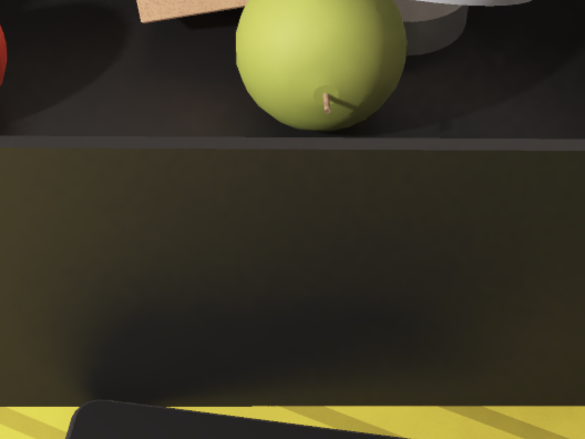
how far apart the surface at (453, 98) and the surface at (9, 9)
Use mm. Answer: Approx. 216 mm.
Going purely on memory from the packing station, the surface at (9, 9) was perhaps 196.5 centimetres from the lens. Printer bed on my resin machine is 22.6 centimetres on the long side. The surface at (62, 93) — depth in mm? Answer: Approx. 609 mm.
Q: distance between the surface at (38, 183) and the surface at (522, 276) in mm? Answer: Approx. 159 mm.
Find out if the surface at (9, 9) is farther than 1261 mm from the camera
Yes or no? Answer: No.
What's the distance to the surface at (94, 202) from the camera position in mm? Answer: Approx. 418 mm.
